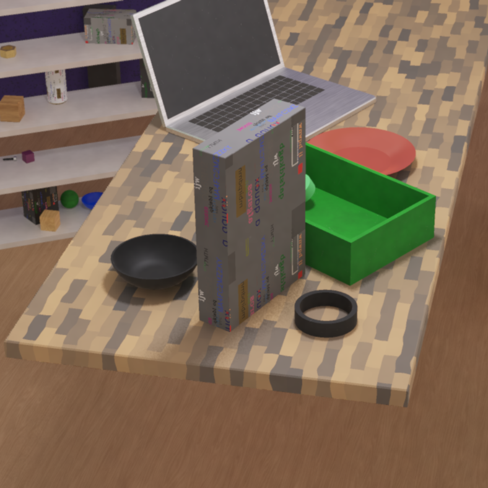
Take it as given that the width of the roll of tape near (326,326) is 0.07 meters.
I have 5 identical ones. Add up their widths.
0.35 meters
